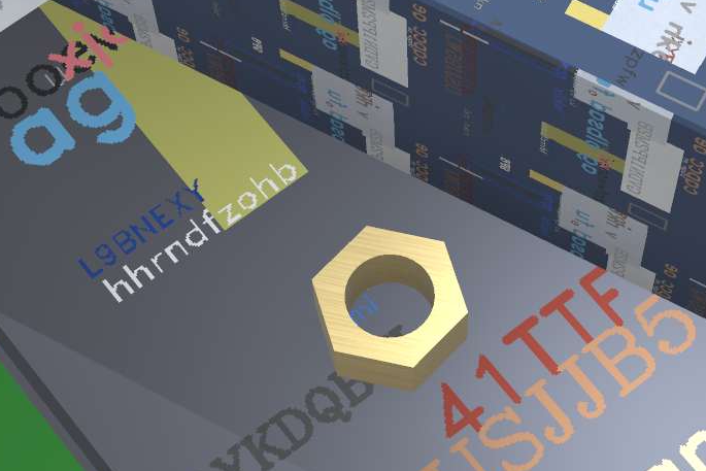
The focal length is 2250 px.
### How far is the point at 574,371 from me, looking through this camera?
422 mm

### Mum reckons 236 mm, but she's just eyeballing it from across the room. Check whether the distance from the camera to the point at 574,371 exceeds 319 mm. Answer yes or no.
yes

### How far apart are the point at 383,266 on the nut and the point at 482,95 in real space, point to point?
46 mm

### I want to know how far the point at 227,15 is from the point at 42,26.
53 mm

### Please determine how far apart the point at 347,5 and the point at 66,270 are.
84 mm

